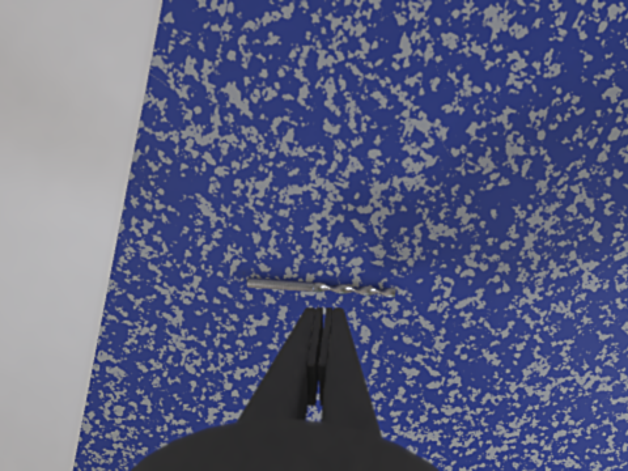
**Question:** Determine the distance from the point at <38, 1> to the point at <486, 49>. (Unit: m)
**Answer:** 0.163 meters

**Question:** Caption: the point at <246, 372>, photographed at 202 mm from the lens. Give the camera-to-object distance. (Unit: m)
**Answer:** 0.202 meters

